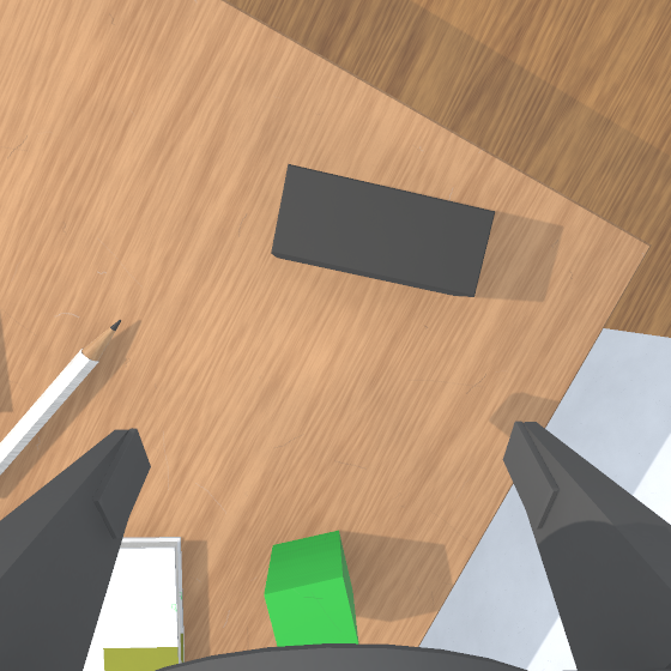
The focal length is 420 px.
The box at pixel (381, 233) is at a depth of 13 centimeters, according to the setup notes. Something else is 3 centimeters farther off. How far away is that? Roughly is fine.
Going by the figure you gave, it's 16 centimeters.
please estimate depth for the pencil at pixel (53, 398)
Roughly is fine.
The camera is 15 centimeters from the pencil at pixel (53, 398).
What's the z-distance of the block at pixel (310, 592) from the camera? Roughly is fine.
That's 14 centimeters.
